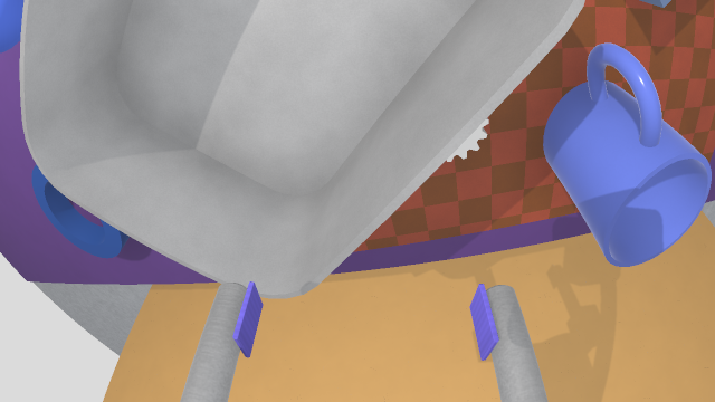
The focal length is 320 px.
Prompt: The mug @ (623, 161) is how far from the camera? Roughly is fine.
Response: 10 centimeters

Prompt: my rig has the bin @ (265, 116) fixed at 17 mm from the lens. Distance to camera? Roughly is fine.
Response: It looks closer to 17 centimeters, so I'd double-check that 17 mm.

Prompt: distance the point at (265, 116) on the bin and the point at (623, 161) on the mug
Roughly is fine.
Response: 18 centimeters

